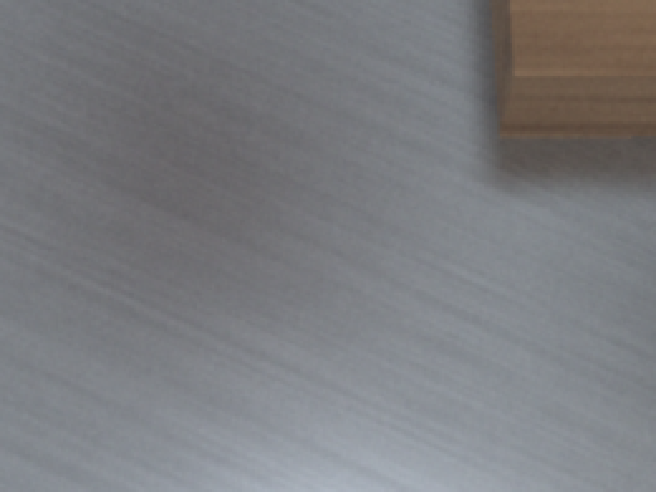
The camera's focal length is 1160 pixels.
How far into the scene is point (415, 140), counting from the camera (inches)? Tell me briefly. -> It's about 6.6 in away.
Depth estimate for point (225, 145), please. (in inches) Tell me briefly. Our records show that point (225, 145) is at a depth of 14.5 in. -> 14.5 in.
